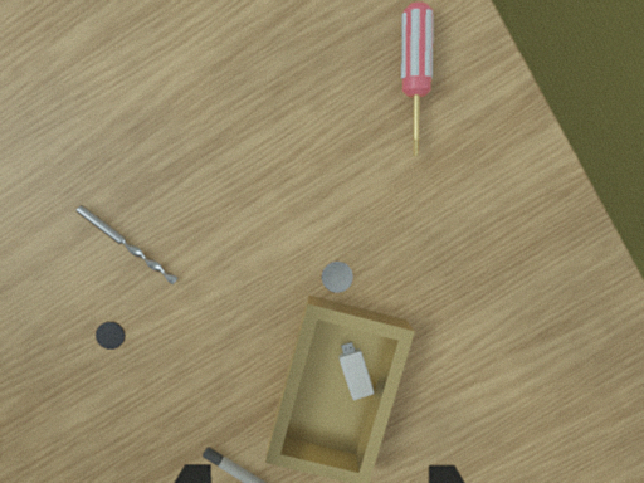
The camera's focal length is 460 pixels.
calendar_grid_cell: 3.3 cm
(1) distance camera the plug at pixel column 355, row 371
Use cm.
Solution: About 29.8 cm
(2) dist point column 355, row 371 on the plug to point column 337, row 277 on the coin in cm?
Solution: About 6.3 cm
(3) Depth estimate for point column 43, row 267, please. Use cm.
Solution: About 29.5 cm
